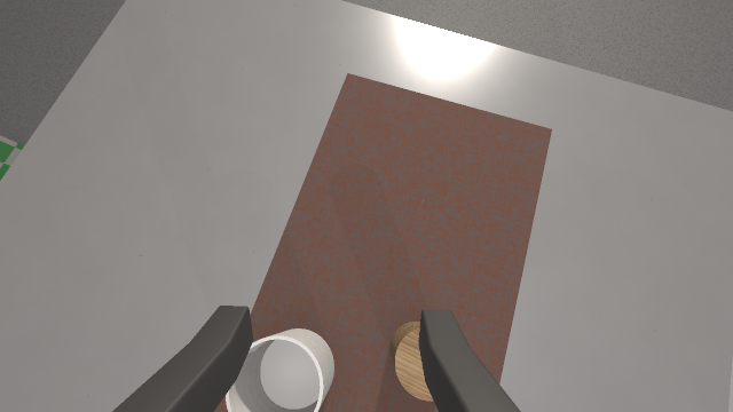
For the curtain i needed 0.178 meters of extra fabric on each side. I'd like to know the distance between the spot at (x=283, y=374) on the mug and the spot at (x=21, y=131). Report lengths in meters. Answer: I'd say 1.411 meters.
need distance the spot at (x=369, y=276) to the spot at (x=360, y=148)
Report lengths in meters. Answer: Around 0.165 meters, point to point.
